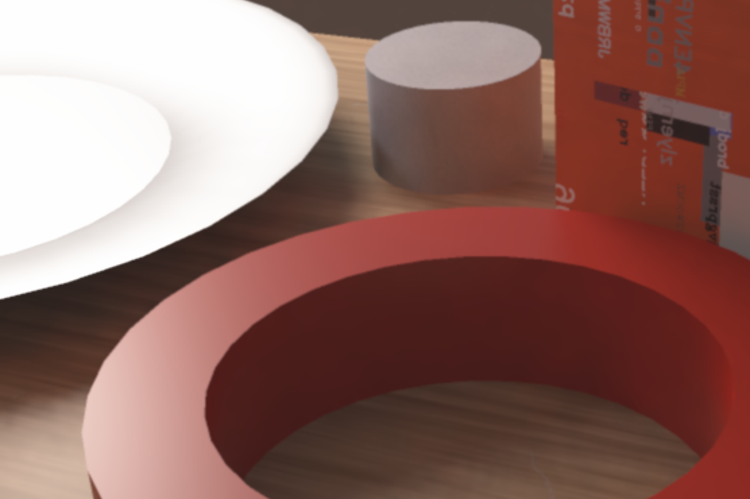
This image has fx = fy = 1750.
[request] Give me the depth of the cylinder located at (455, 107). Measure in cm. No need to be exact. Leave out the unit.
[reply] 35
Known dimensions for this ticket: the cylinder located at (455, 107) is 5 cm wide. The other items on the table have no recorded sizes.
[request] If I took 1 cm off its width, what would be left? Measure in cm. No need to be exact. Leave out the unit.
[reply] 4
